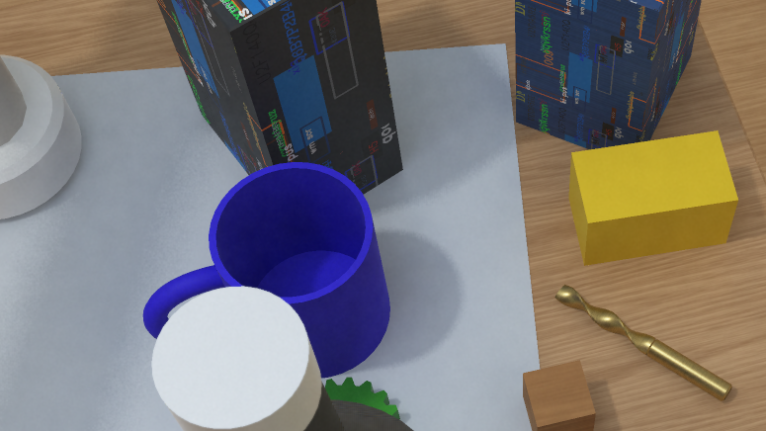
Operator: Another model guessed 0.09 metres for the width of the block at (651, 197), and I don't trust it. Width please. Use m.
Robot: 0.07 metres
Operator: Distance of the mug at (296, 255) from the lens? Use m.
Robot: 0.59 metres
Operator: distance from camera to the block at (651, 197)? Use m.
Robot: 0.56 metres
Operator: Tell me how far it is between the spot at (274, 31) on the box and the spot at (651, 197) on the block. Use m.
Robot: 0.18 metres
